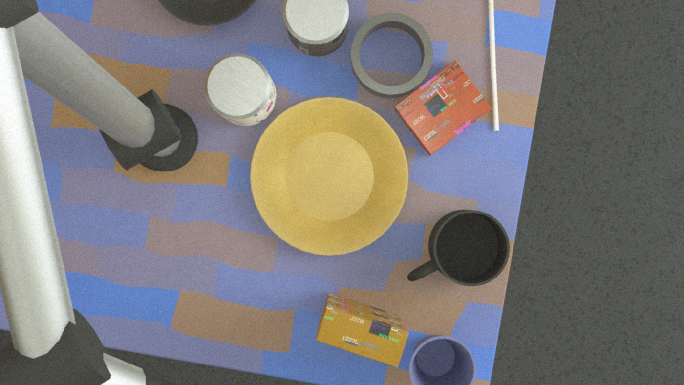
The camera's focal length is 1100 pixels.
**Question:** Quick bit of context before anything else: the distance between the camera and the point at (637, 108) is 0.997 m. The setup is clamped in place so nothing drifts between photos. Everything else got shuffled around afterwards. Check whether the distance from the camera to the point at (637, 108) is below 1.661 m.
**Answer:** yep

